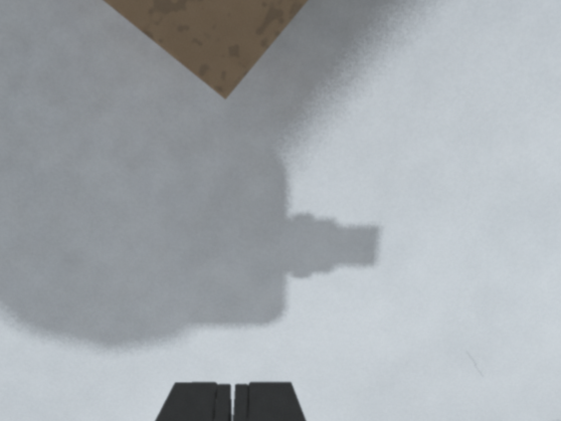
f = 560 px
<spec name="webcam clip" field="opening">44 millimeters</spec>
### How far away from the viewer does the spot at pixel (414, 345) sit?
151 millimeters

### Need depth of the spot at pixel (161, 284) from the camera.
140 millimeters

